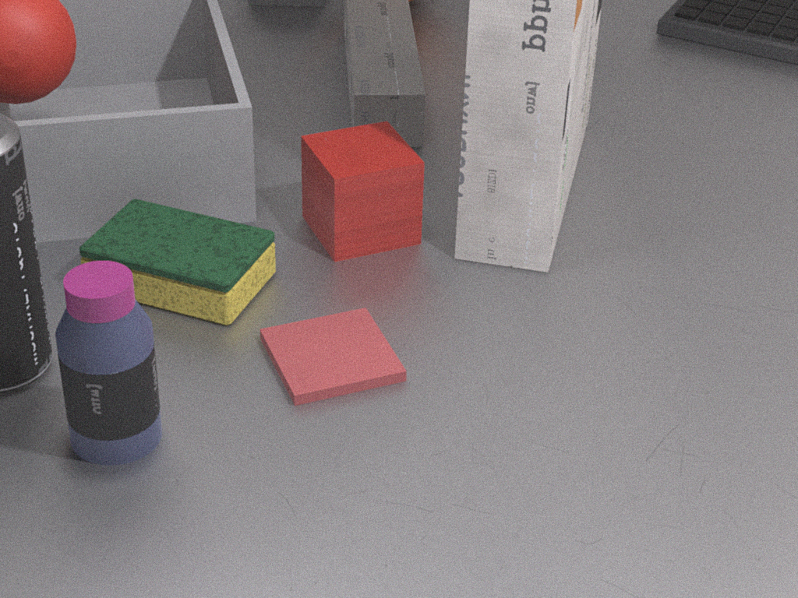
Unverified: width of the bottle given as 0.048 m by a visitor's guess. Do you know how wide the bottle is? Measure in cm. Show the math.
Depth ~ 61.7 cm
Edge pixels: (60, 367), (155, 357)
Apparent size = sqrt((155 - 60)**2 + (367 - 357)**2) = 96 px
Focal length ~ 1380 px
Physical size = depth * apparent size / focal length = 61.7 * 96 / 1380 = 4.3 cm
